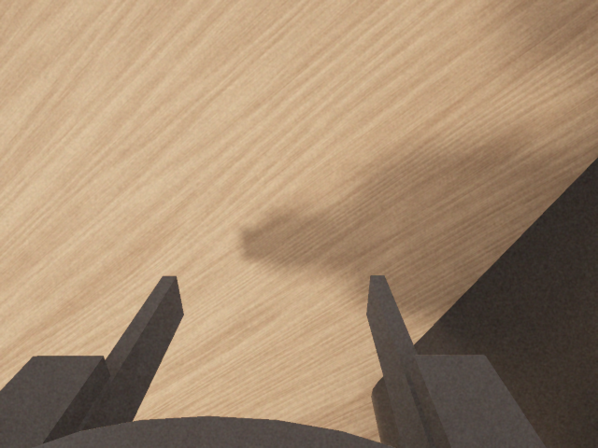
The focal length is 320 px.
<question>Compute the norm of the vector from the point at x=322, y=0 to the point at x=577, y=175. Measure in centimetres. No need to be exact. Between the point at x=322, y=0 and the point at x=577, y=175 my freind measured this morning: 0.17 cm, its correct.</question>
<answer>About 11 cm, going by the photo. Is 0.17 cm a typo?</answer>
